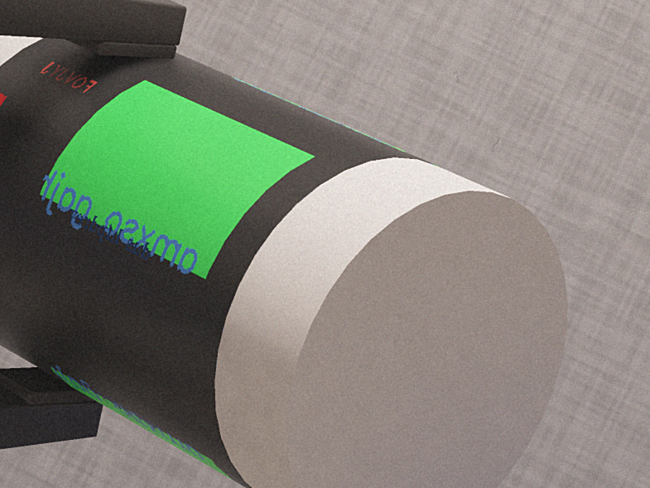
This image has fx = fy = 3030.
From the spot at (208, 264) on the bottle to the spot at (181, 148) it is 22mm.
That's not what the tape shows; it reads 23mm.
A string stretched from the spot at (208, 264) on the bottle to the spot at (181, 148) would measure 23mm.
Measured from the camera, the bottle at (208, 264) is 421mm away.
